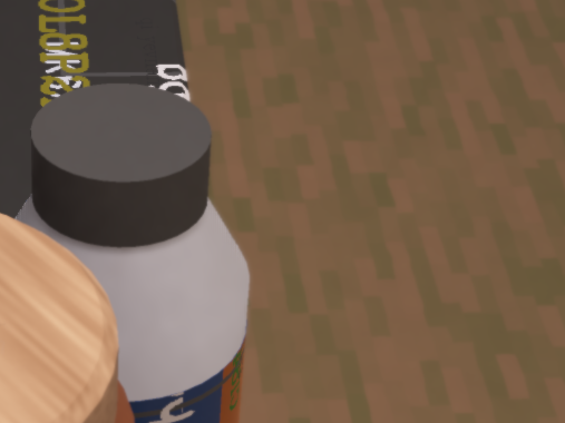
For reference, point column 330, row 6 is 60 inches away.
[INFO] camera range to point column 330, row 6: 60 inches
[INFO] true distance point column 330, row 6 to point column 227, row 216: 12.3 inches
